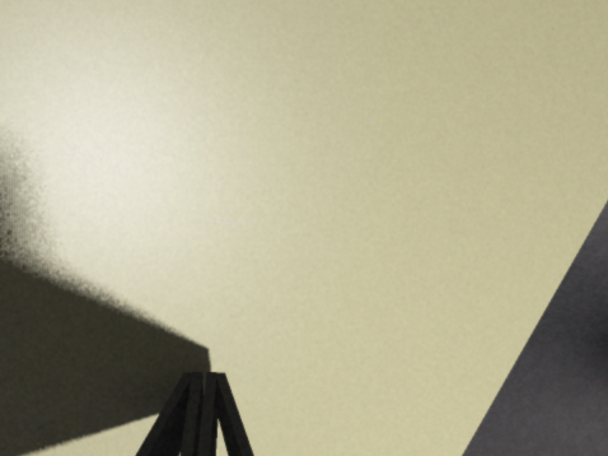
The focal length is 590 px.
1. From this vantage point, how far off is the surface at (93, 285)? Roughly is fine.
10cm
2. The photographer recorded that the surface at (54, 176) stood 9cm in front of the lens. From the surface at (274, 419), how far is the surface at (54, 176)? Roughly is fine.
9cm
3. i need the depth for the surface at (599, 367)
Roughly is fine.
222cm
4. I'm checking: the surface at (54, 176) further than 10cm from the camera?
No
